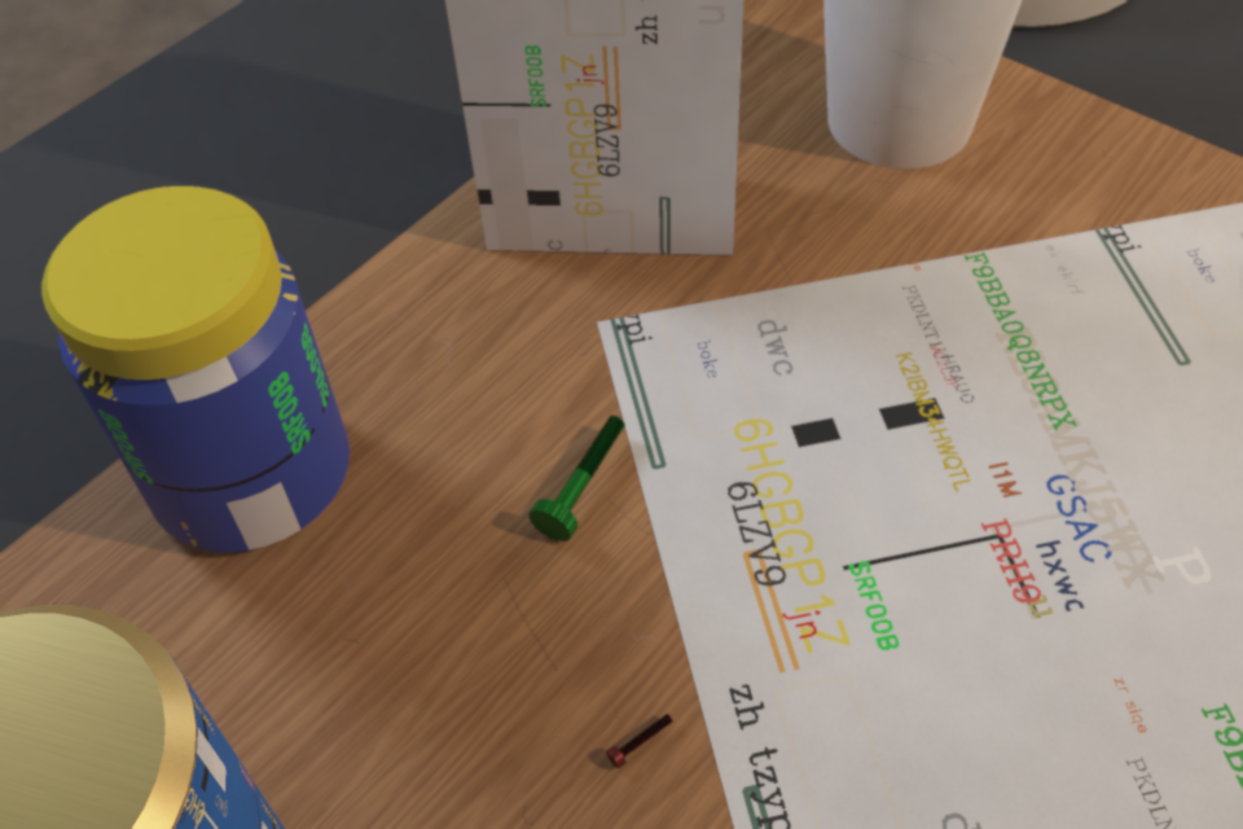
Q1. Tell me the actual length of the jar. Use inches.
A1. 4.1

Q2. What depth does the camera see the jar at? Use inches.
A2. 12.9

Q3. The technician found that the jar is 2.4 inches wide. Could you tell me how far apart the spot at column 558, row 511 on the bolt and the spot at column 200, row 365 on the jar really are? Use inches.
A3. 4.3

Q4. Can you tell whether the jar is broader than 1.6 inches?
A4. Yes

